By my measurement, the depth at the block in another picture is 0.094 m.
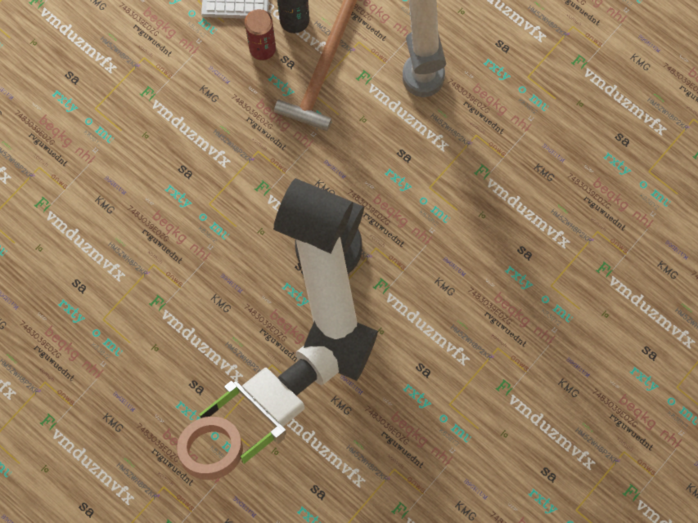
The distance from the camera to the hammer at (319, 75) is 3.19 m.
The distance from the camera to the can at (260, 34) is 3.1 m.
